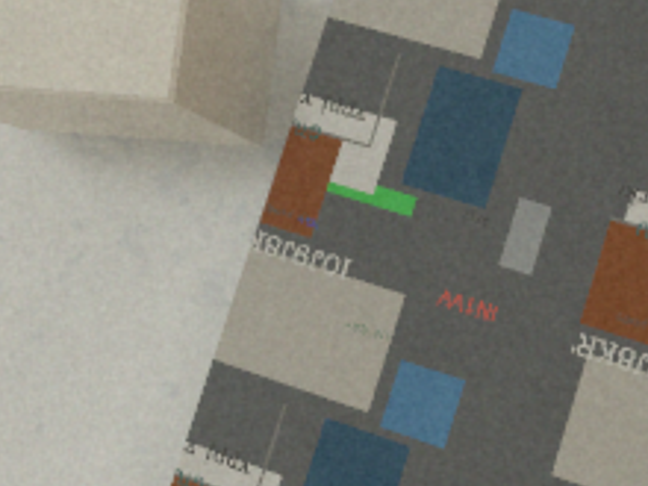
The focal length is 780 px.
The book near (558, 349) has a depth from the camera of 14.9cm.
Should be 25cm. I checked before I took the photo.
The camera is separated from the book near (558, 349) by 25cm.
